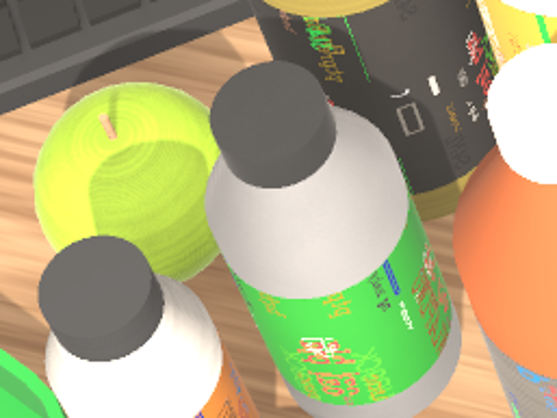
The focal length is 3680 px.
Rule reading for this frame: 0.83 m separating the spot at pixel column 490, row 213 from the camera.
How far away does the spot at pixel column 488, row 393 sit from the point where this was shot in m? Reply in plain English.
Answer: 0.972 m from the camera.
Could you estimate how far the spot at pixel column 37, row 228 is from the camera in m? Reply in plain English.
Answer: 1.032 m from the camera.
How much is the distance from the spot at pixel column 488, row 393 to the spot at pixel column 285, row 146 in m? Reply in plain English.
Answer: It comes to 0.123 m.
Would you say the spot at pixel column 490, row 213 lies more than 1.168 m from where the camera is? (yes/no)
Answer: No.
